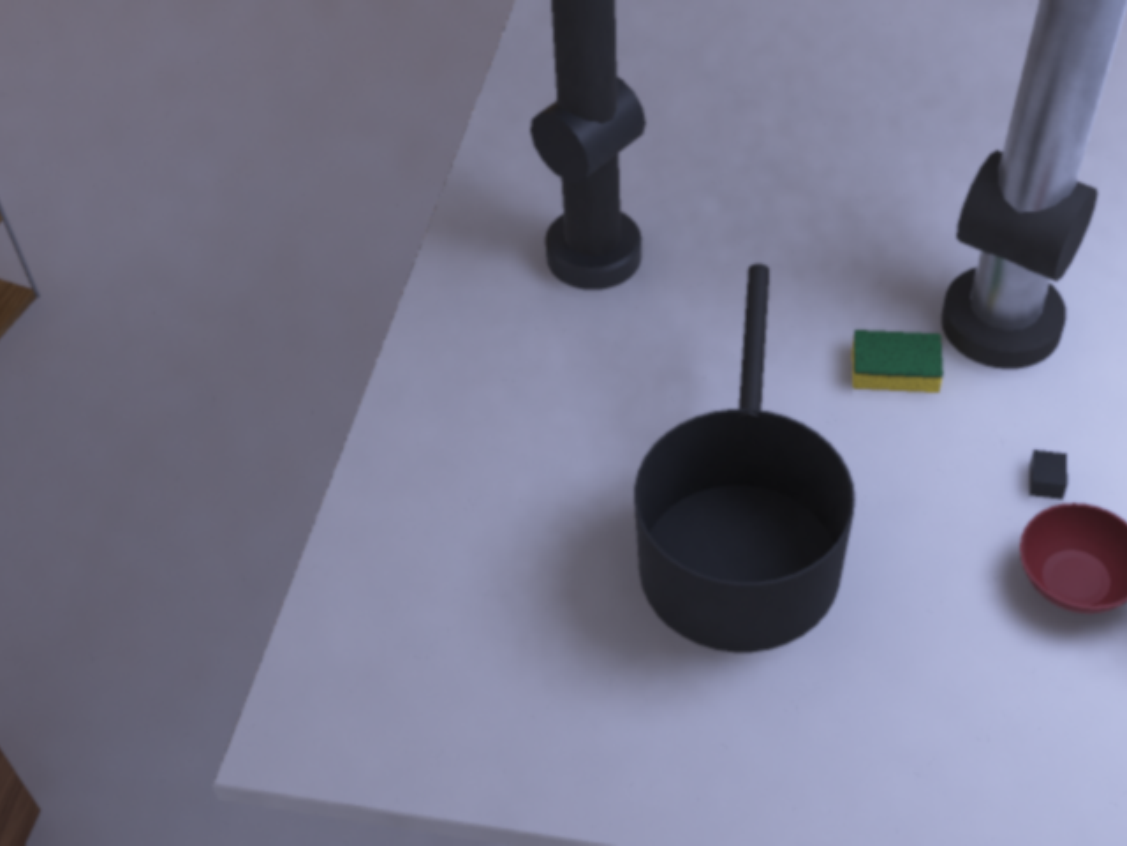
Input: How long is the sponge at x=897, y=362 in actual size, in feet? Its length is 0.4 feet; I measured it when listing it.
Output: It's 0.4 feet, as stated.
